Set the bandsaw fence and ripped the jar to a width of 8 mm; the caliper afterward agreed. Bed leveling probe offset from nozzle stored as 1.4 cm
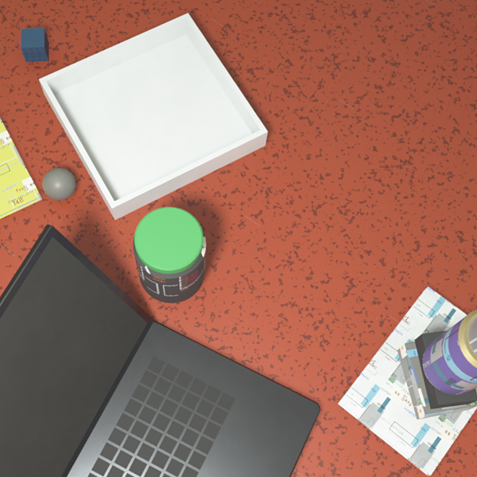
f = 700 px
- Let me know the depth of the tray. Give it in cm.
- 98 cm
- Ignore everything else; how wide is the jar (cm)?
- 8 mm can't be right. It looks like about 8 cm.
